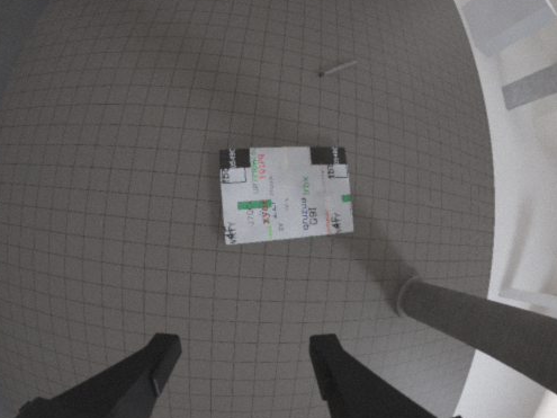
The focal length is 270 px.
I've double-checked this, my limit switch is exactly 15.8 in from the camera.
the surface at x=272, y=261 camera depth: 15.9 in.
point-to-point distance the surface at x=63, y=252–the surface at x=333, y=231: 17.5 in.
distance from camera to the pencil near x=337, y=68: 17.6 in.
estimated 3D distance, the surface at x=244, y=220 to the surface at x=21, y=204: 16 in.
